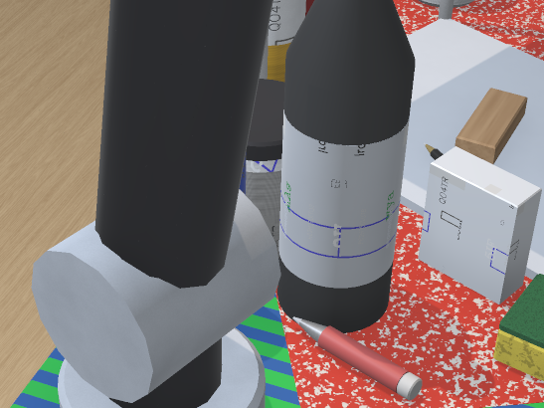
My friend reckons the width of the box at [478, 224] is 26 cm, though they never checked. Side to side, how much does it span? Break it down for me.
Depth ≈ 81.7 cm
Opposite edges: (426, 200), (530, 251)
Apparent size = √((530 − 426)² + (251 − 200)²) = 116 px
Focal length ≈ 1210 px
Actual size = depth × apparent size ÷ focal length = 81.7 × 116 ÷ 1210 = 7.8 cm
